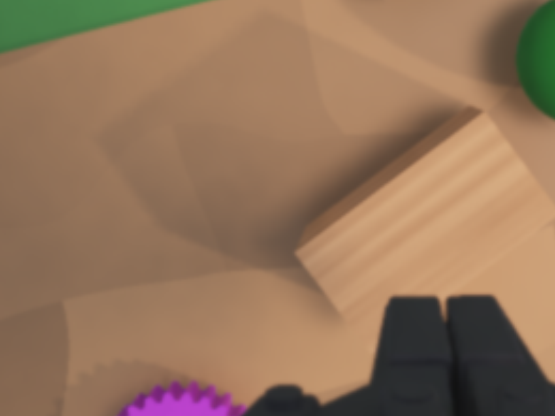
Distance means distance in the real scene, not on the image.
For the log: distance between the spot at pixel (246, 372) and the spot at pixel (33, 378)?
about 67 millimetres
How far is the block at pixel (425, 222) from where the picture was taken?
about 206 millimetres
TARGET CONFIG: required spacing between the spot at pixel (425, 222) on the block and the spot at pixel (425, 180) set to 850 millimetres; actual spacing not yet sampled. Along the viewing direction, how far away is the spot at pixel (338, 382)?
about 253 millimetres
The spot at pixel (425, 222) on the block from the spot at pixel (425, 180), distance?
about 12 millimetres
